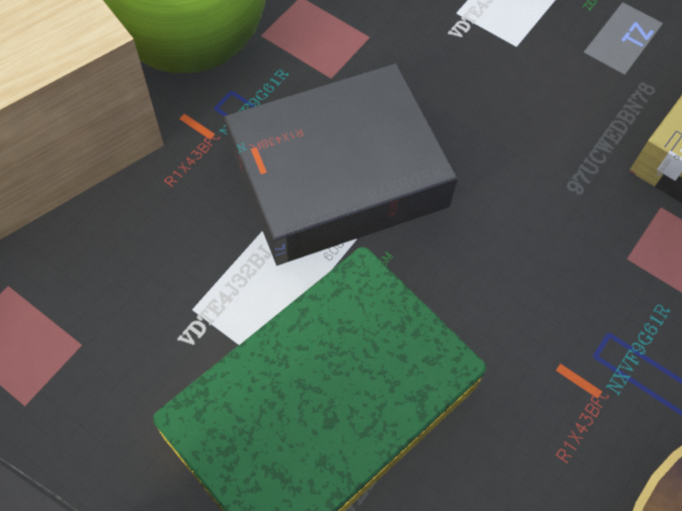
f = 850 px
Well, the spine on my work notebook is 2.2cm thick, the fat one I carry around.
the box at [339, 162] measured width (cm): 8.8
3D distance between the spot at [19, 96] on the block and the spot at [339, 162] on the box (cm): 13.7
